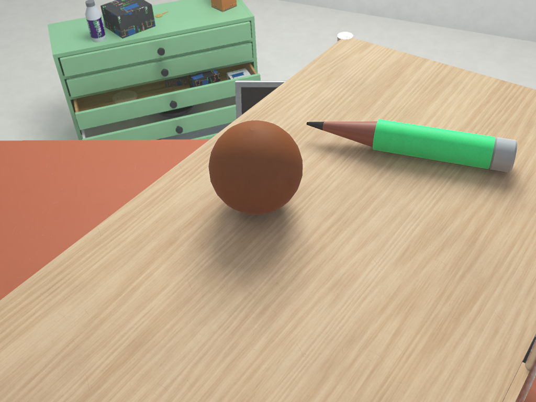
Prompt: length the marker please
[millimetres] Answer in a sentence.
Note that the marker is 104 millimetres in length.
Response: The span of the marker along its longest direction is 104 millimetres.

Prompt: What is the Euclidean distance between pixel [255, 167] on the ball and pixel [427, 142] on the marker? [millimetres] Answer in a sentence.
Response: The direct distance between pixel [255, 167] on the ball and pixel [427, 142] on the marker works out to 95 millimetres.

